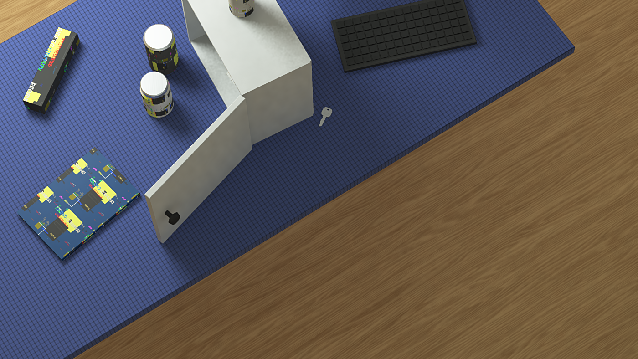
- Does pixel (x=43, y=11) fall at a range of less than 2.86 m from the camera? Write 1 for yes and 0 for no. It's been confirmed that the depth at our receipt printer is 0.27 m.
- 0
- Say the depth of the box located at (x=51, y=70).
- 3.54 m
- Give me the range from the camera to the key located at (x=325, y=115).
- 3.53 m
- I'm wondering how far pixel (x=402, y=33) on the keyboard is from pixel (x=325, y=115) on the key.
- 0.26 m
